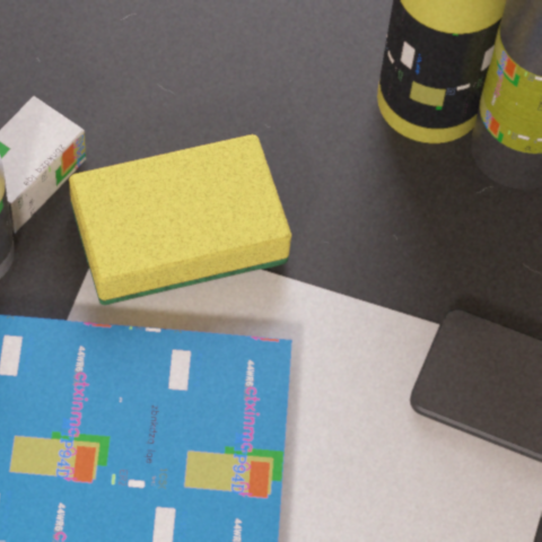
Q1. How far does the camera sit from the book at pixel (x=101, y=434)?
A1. ~107.1 cm.

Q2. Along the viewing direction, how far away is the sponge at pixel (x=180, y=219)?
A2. ~111.8 cm.

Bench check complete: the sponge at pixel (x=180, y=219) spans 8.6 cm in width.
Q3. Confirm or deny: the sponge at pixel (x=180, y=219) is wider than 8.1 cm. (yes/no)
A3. Yes.

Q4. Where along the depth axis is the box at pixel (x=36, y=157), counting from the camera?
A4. ~124.8 cm.

